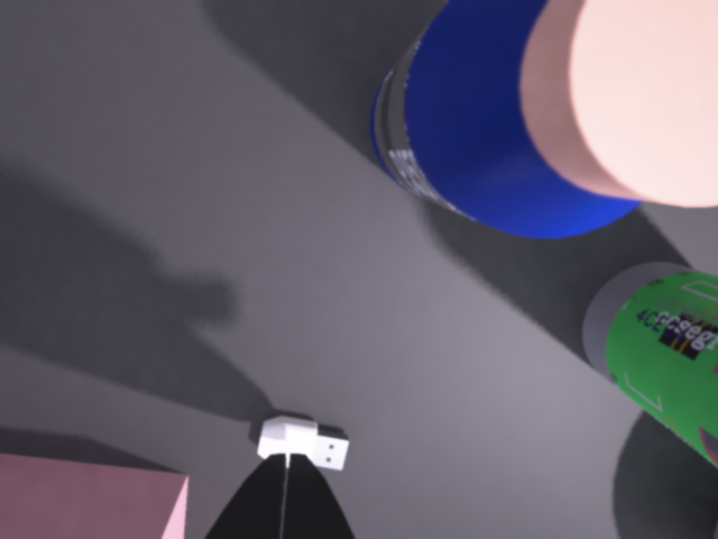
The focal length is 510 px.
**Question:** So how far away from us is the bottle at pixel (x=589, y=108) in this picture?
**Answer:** 5.4 centimeters

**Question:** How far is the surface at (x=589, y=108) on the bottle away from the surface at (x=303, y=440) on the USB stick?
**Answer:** 15.2 centimeters

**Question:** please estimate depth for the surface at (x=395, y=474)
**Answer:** 19.2 centimeters

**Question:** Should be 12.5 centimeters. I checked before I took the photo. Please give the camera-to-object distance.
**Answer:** 12.5 centimeters

